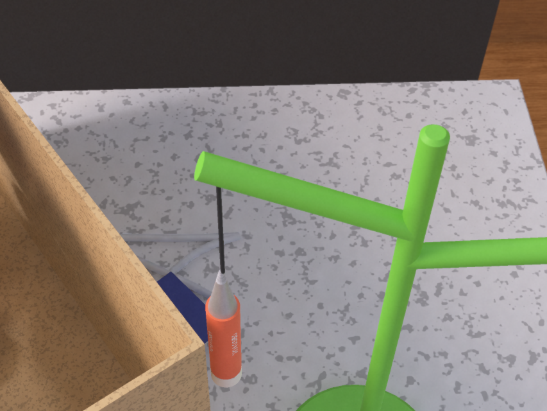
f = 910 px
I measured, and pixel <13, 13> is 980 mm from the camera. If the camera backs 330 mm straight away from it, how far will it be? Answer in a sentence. Going by the figure you gave, it's 1310 mm.
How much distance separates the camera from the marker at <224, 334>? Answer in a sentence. The depth is 502 mm.
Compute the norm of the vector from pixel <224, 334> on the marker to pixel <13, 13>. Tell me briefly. Straight line: 608 mm.
